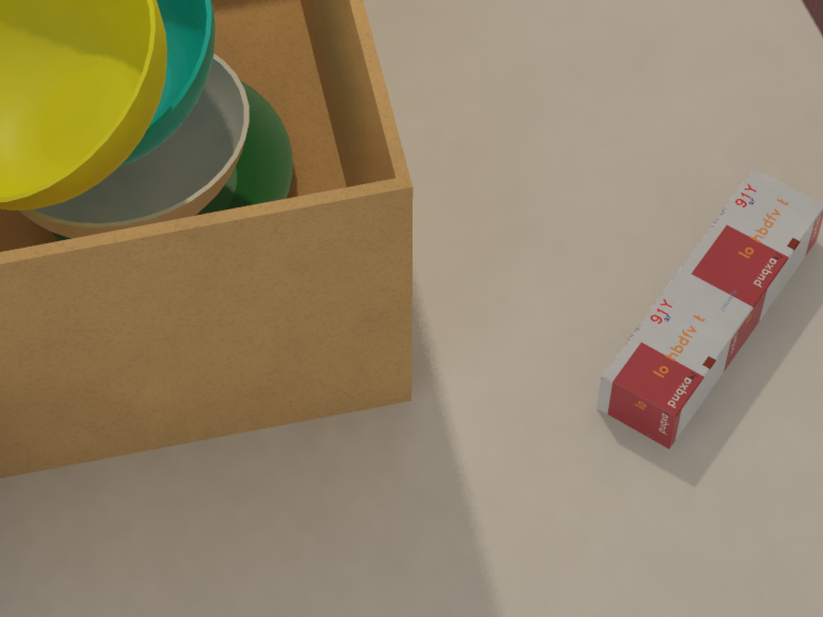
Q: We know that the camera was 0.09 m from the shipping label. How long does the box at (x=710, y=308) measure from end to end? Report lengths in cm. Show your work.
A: Distance from the camera: about 136.5 cm
Opposite edges: (626, 425), (793, 189)
Span in pixels = sqrt((793 - 626)^2 + (425 - 189)^2) = 289 px
Focal length: about 2370 px
Real span = distance from the camera * span in pixels / focal length = 136.5 * 289 / 2370 = 16.6 cm
